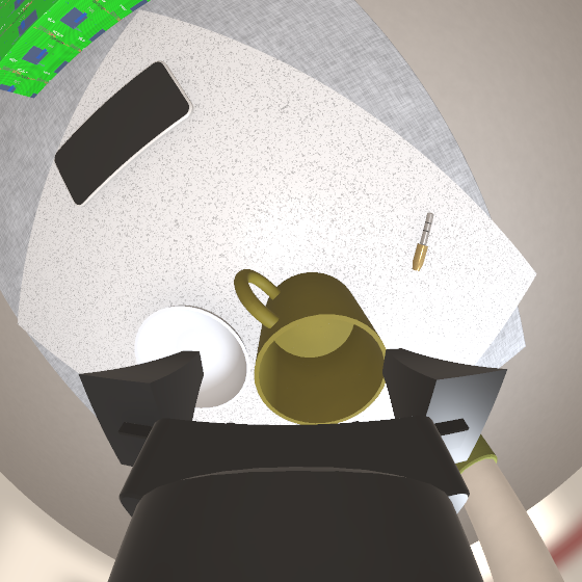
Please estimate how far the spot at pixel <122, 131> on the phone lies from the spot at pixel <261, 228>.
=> 158 mm
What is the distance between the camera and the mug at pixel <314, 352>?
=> 277 mm
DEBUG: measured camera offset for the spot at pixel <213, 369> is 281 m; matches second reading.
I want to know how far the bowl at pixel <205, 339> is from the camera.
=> 271 mm
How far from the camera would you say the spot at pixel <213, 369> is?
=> Roughly 281 mm. The 281 m figure must have the wrong number or unit.
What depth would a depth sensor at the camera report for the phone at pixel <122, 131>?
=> 204 mm
